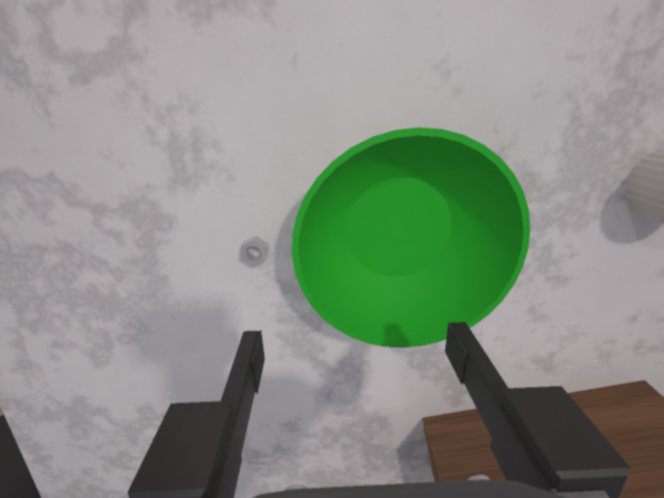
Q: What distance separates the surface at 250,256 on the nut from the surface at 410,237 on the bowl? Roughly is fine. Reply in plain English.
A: Roughly 8 centimetres.
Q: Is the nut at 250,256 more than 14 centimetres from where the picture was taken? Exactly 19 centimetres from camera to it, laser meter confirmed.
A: yes
